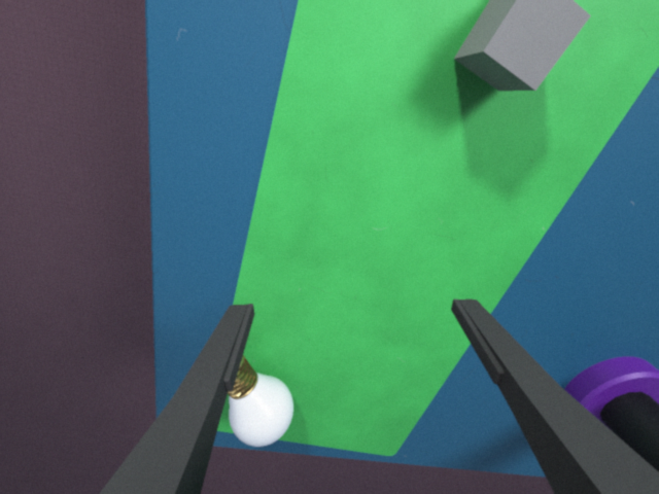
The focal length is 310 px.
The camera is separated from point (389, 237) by 22.2 cm.
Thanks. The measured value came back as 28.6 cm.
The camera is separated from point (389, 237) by 28.6 cm.
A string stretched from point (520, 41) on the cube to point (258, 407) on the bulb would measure 35.7 cm.
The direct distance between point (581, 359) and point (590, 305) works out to 8.5 cm.
